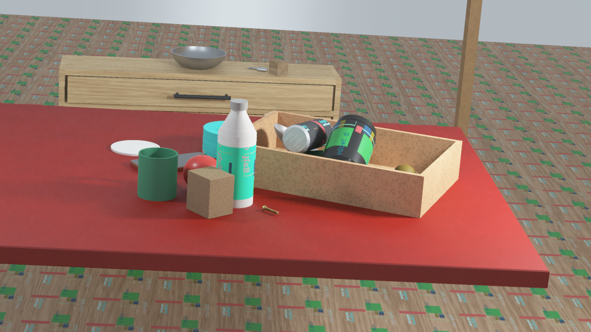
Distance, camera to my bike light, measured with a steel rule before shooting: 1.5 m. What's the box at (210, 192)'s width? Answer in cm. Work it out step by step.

Distance ≈ 213.4 cm
Opposite edges: (187, 191), (233, 193)
Apparent span = √((233 - 187)² + (193 - 191)²) = 46 px
Focal length ≈ 1280 px
Physical span = distance × apparent span / focal length = 213.4 × 46 / 1280 = 7.7 cm
